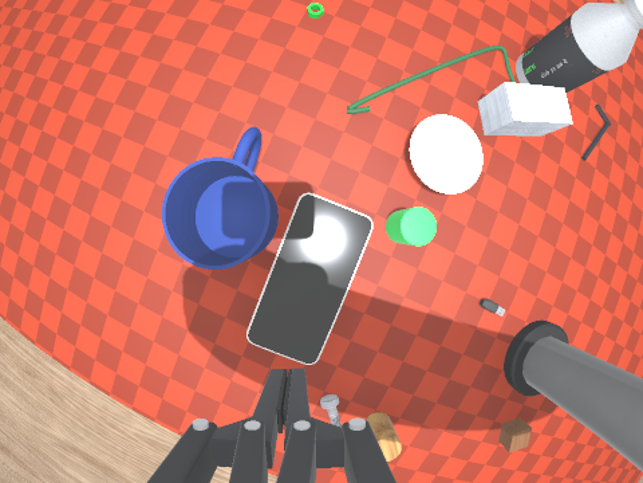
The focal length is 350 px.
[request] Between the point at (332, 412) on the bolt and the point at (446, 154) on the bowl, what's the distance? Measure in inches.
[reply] 11.3
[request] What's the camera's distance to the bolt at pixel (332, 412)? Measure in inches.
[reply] 13.1
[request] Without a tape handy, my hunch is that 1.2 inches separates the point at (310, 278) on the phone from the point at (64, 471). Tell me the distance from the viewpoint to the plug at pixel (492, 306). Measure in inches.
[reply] 13.3
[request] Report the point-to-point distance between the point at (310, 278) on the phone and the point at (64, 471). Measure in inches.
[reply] 58.7
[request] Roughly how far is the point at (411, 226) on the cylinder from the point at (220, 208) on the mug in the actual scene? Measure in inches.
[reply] 7.1
